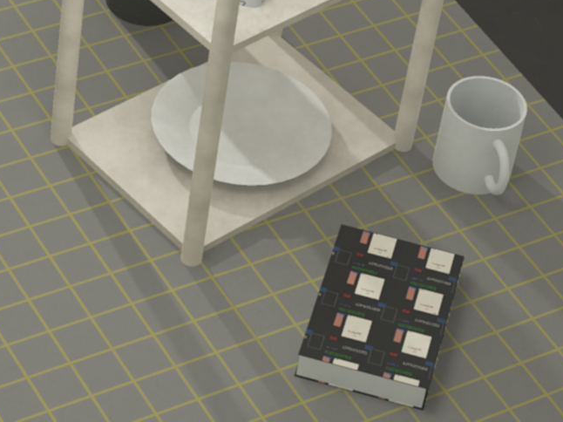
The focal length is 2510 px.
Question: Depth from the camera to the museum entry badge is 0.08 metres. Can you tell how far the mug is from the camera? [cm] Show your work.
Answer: Real size: about 8.2 cm
Edges: (440, 126), (518, 144)
Size in pixels = sqrt((518 - 440)^2 + (144 - 126)^2) = 80 px
Depth = focal length * real size / size in pixels = 2510 * 8.2 / 80 = 257.3 cm
